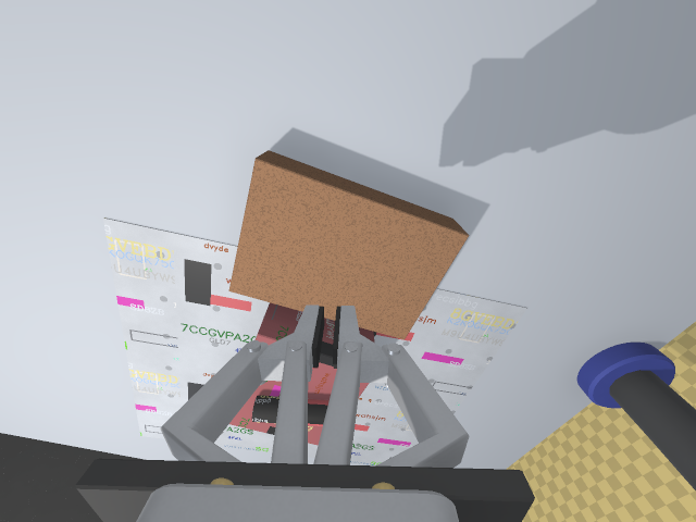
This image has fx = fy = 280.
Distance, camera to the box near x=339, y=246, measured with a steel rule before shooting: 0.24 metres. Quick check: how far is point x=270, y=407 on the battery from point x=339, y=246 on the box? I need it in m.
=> 0.17
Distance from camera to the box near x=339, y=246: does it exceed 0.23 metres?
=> yes
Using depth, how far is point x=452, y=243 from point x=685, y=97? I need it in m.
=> 0.21
